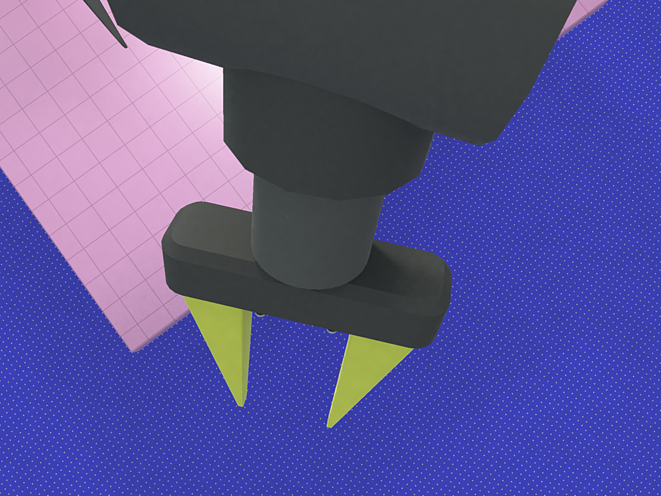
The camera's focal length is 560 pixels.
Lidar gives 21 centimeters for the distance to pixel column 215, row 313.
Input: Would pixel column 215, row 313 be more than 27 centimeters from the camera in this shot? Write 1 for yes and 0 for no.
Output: 0
